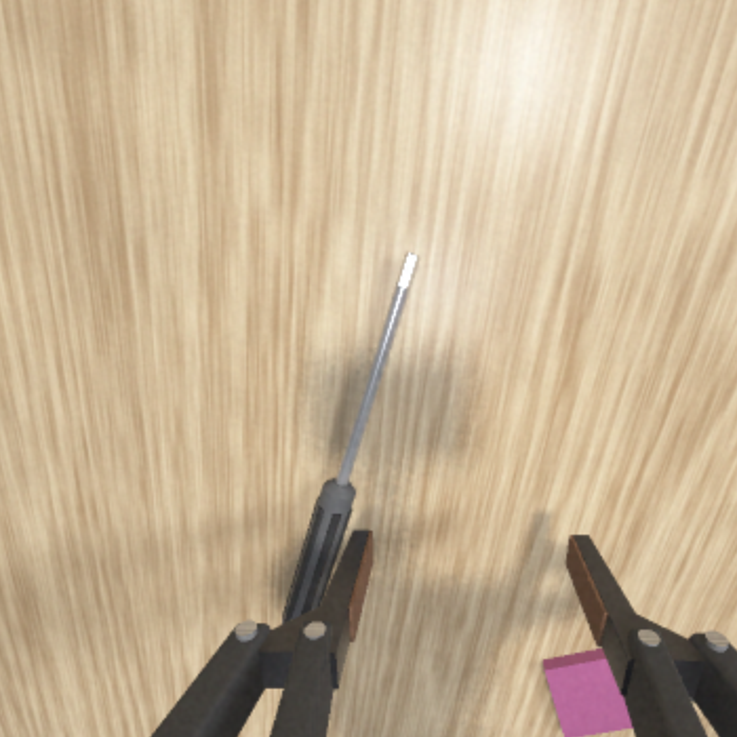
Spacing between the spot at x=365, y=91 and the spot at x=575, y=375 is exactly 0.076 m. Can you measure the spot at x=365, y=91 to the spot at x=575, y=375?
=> 0.076 m
